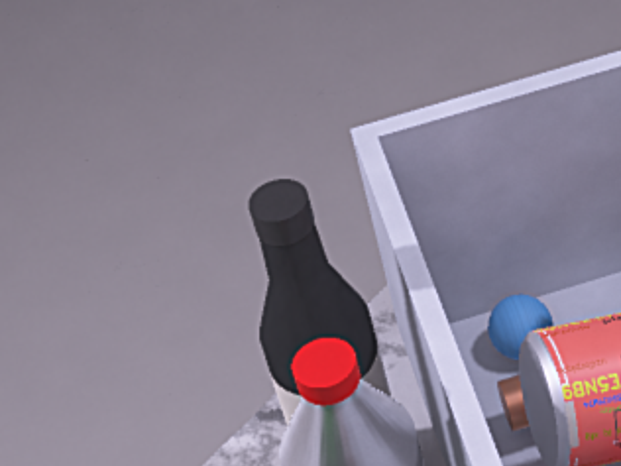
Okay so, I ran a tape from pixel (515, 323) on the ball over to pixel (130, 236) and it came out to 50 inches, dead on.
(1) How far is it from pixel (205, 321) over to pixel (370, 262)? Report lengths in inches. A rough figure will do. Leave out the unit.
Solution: 9
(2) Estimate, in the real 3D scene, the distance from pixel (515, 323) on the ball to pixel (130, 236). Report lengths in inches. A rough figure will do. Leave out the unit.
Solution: 50
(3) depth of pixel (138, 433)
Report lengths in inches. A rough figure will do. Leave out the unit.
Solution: 78
